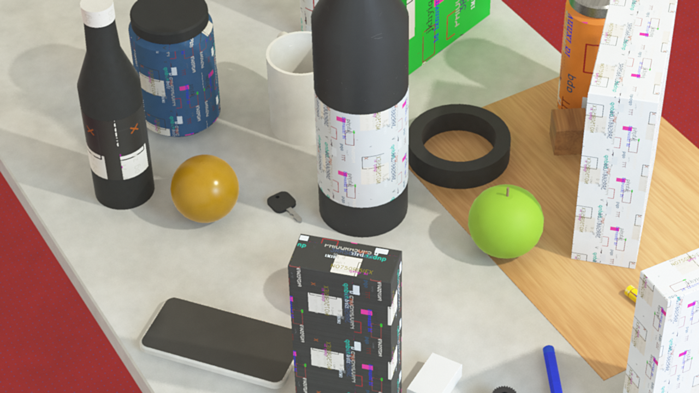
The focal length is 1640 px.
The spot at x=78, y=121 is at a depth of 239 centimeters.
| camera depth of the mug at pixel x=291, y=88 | 227 centimeters |
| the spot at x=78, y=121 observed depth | 239 centimeters |
